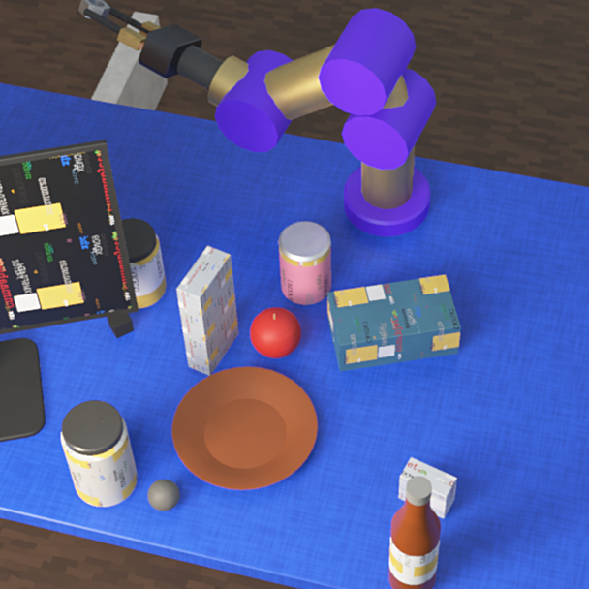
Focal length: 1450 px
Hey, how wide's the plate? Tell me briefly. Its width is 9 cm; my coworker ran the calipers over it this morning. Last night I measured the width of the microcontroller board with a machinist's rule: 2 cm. 9 cm
